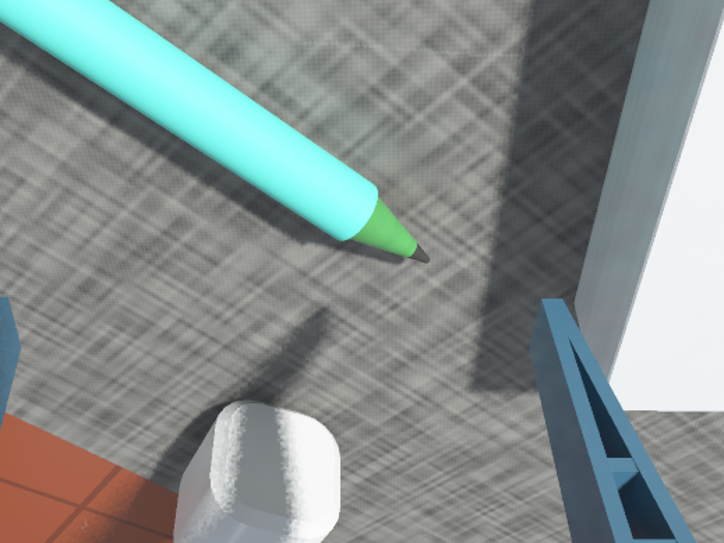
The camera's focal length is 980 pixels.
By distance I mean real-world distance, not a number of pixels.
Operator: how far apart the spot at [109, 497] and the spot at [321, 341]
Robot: 80 mm
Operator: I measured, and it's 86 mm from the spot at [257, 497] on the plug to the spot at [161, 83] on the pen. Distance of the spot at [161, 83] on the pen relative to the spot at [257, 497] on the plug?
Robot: 86 mm
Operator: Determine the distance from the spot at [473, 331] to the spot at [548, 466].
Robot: 50 mm
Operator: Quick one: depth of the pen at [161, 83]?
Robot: 136 mm
